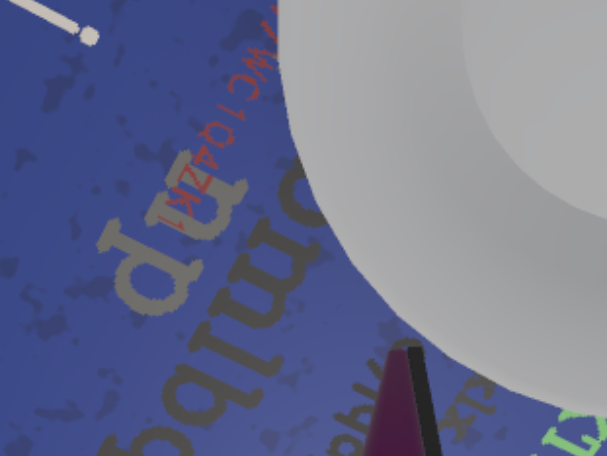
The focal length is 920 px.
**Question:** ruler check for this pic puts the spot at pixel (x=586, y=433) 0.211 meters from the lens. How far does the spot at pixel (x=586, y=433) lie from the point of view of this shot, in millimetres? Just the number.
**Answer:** 211

